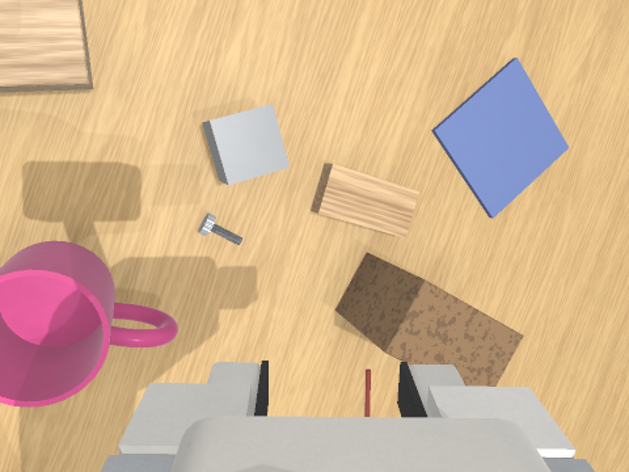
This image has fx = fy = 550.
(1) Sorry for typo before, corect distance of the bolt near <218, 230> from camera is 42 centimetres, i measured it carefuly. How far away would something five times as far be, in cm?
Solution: 210 cm
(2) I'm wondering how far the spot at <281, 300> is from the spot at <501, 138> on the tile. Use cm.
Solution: 23.9 cm
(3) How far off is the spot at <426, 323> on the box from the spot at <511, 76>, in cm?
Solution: 24 cm
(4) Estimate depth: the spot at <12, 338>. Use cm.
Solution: 38.4 cm
